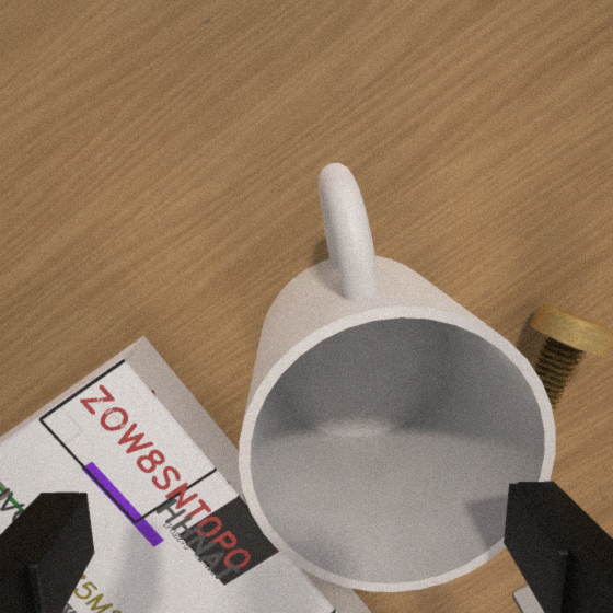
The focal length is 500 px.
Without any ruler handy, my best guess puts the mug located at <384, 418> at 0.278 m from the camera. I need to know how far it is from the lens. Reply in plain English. 0.225 m, roughly.
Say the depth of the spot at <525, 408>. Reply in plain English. Depth: 0.144 m.
